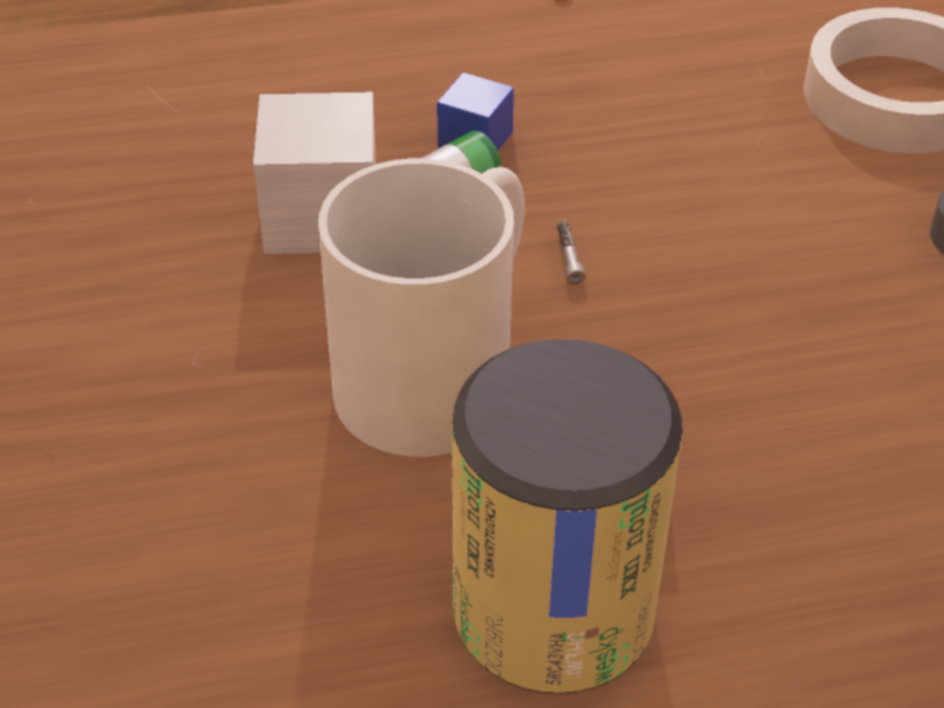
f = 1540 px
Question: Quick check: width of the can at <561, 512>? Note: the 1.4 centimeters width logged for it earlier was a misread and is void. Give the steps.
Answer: Depth ≈ 50.5 cm
Opposite edges: (453, 516), (668, 516)
Apparent size = 668 - 453 = 215 px
Real size = depth * apparent size / focal length = 50.5 * 215 / 1540 = 7.1 cm
